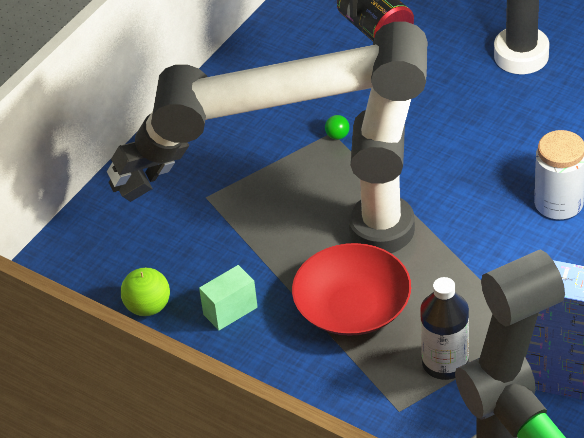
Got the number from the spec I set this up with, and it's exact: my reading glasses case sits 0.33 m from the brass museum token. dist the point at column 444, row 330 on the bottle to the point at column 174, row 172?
0.62 m

